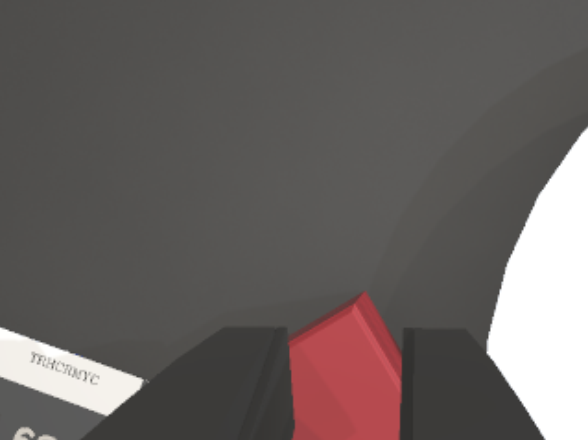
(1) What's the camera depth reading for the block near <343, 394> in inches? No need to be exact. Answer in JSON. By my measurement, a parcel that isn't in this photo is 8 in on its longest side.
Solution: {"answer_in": 5}
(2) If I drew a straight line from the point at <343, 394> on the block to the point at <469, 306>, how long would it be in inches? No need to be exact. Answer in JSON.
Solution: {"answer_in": 1}
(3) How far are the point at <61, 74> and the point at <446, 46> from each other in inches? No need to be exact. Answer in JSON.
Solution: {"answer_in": 3}
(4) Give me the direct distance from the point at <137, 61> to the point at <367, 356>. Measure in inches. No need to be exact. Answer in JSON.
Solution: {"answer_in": 3}
